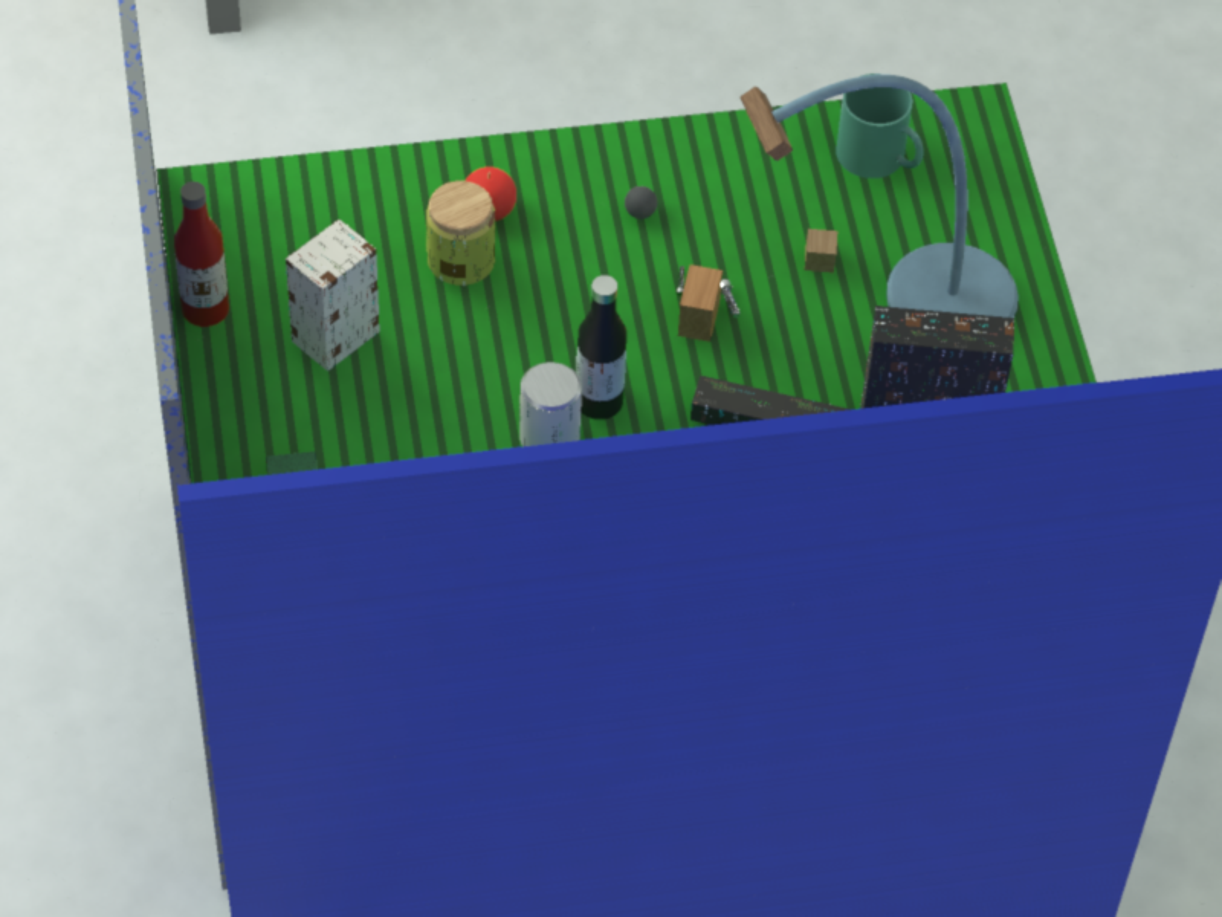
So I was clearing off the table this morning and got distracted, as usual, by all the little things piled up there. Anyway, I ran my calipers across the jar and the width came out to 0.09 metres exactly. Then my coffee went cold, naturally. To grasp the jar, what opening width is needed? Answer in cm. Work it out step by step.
Real size ≈ 9.0 cm (as stated)
So the width is 9.0 cm.
